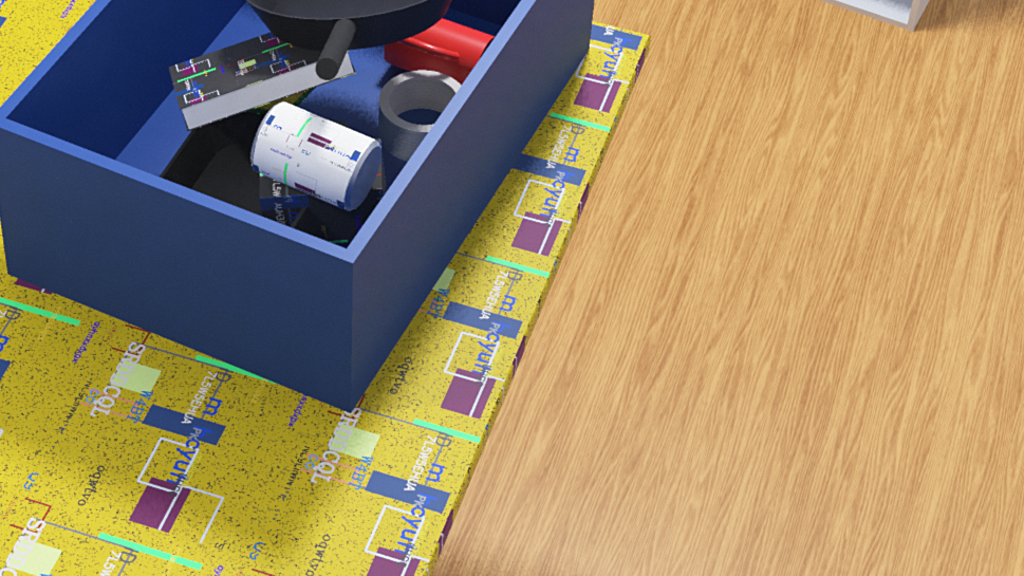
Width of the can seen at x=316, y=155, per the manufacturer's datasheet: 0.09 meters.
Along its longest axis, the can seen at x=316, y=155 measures 0.15 meters.
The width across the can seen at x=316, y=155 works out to 0.09 meters.
